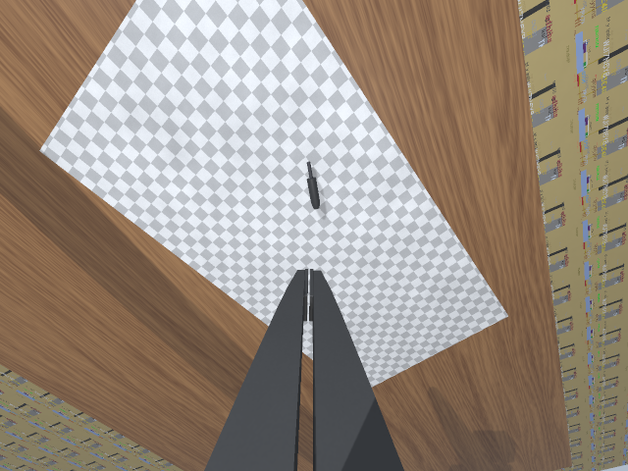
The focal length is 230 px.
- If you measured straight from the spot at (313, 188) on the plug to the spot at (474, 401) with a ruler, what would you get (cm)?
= 53
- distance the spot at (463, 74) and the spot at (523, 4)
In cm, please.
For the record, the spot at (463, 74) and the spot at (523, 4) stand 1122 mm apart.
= 112.2
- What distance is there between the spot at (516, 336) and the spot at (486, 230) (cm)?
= 21.4
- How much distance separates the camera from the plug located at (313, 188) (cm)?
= 24.5
